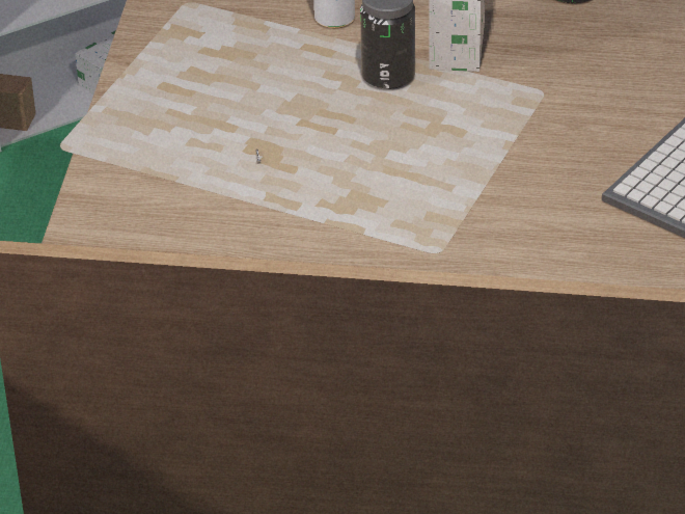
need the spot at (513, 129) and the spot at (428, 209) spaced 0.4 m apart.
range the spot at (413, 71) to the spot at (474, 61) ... 0.08 m.
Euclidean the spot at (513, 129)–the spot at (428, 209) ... 0.19 m.
